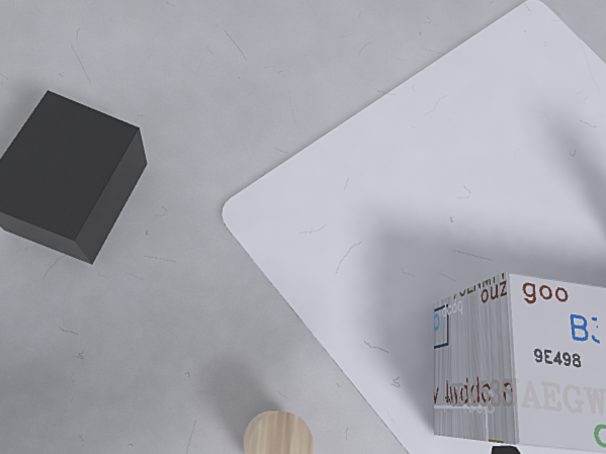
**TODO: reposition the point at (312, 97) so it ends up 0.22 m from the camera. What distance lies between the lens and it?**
approx. 0.24 m

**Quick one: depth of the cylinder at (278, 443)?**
approx. 0.159 m

